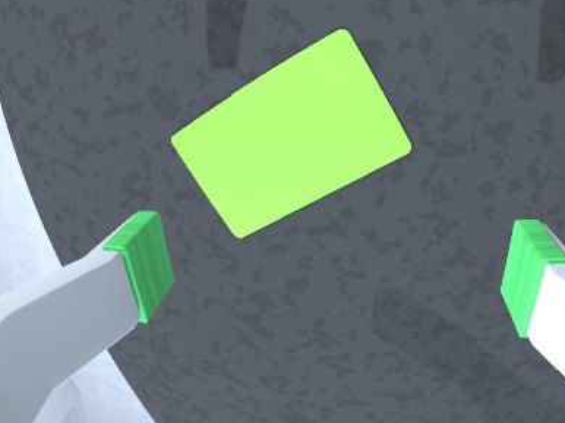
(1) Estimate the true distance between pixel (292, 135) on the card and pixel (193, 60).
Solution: 0.05 metres
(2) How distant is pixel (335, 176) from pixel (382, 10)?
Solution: 0.067 metres
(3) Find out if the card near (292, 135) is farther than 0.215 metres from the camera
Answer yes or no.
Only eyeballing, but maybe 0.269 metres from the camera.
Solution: No
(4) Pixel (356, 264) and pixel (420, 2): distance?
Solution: 0.112 metres
